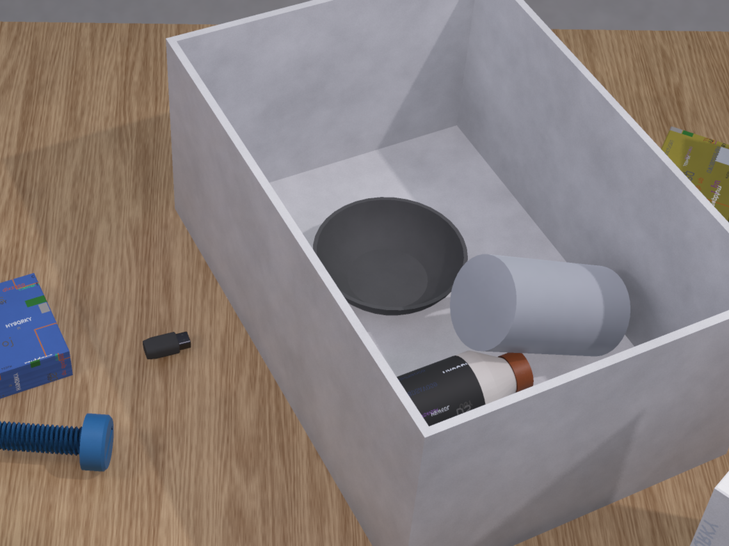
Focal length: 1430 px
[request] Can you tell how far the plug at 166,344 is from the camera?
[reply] About 40.5 inches from the camera.
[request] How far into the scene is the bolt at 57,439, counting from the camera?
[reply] Roughly 37.4 inches.
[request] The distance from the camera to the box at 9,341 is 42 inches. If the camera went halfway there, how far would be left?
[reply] That would be 21 inches.
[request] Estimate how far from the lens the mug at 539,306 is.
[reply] Depth: 40.2 inches.
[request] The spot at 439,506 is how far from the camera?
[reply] Depth: 36 inches.
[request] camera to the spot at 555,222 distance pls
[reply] 46.9 inches from the camera.
